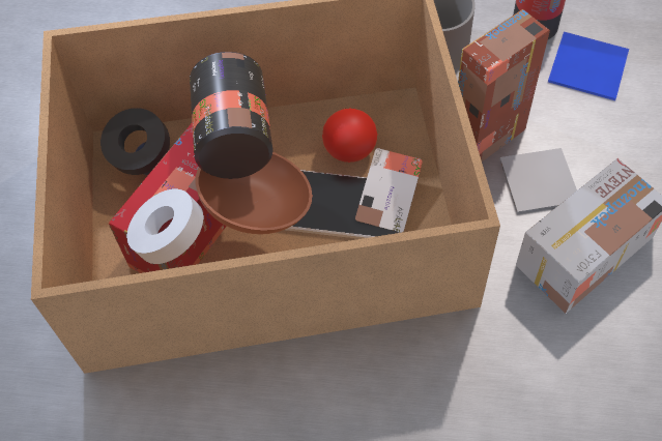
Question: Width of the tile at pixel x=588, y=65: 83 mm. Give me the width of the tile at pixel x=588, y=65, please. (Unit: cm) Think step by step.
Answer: Real size = 8.3 cm (from the question)
So the width is 8.3 cm.
